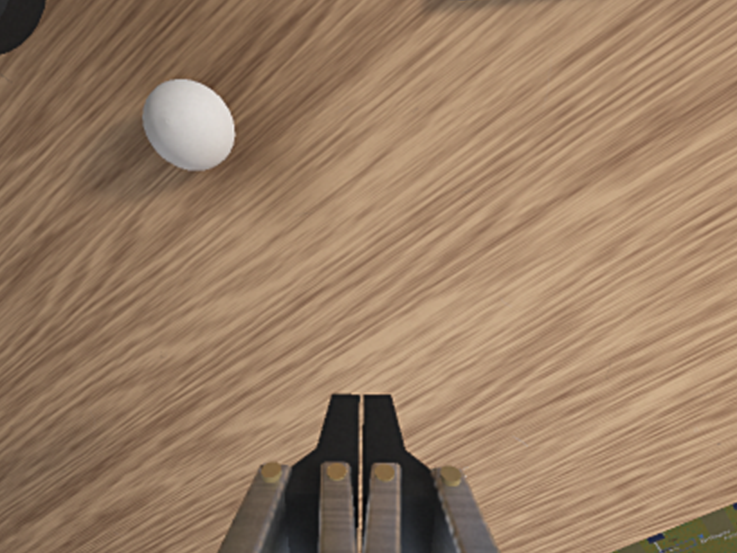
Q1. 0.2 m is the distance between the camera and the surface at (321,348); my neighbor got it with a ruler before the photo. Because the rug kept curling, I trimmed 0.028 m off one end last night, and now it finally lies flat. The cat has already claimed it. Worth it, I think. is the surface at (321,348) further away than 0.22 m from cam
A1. No

